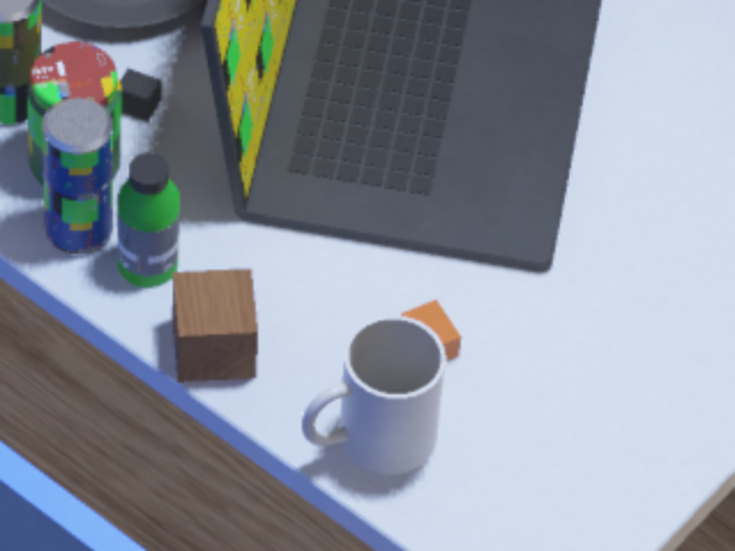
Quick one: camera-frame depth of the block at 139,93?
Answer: approximately 3.29 m
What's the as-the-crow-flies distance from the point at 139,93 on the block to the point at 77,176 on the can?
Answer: approximately 0.16 m
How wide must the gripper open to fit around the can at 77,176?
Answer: approximately 0.05 m
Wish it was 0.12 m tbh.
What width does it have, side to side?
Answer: approximately 0.05 m
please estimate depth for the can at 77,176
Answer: approximately 3.14 m
